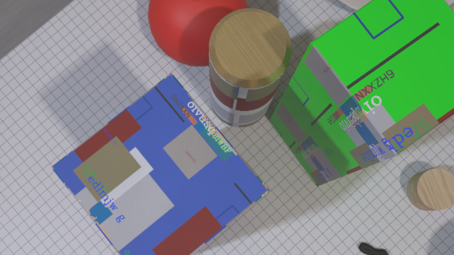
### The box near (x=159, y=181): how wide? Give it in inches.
approximately 2.8 inches

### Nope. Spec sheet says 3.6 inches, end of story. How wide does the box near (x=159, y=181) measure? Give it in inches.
3.6 inches

